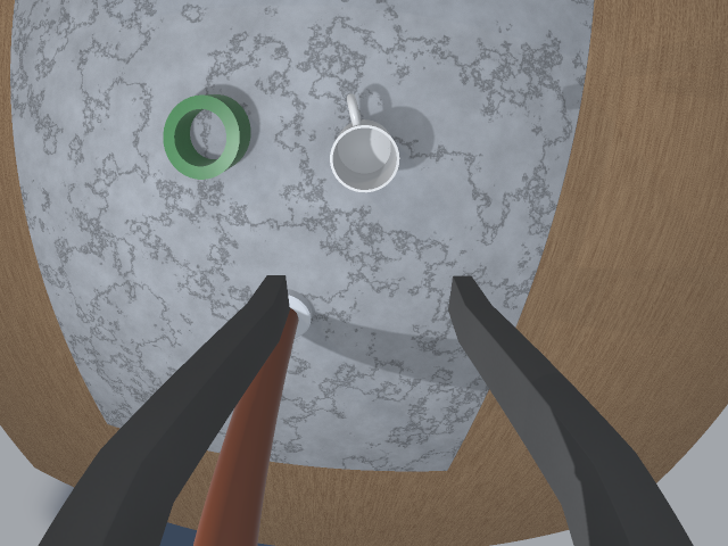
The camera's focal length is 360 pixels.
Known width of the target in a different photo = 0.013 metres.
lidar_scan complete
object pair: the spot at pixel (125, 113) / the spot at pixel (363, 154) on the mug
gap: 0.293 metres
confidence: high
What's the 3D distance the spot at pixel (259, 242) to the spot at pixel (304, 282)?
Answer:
0.074 metres
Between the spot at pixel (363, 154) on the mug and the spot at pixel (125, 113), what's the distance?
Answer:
0.293 metres
